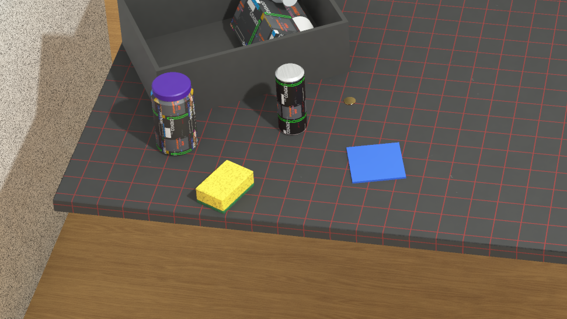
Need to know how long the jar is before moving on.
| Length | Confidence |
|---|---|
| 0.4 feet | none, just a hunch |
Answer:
0.5 feet.
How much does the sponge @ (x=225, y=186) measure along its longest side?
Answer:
0.3 feet.
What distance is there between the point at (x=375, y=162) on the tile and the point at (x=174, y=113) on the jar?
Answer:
1.2 feet.
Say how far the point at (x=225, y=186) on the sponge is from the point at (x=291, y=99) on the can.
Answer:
0.7 feet.
